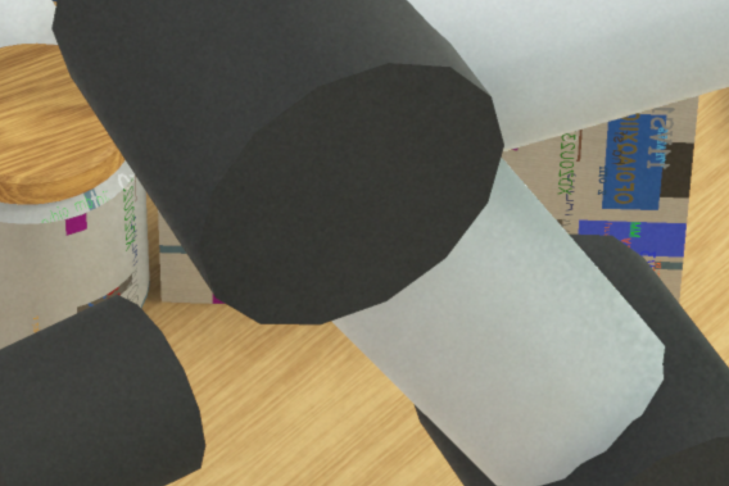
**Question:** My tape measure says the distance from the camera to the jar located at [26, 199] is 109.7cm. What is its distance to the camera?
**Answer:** That's 109.7cm.

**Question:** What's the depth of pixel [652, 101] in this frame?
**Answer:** Depth: 82.9cm.

